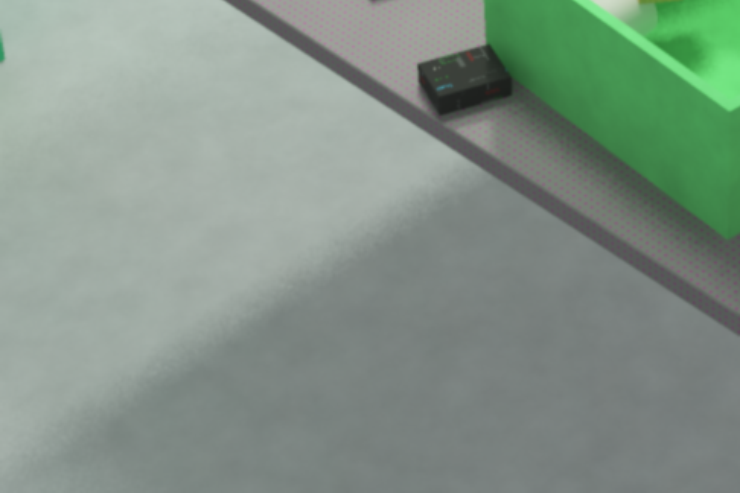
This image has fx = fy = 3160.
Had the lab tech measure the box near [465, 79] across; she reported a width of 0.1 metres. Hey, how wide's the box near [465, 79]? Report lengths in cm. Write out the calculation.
Real size = 10.0 cm (as stated)
Answer: 10.0 cm
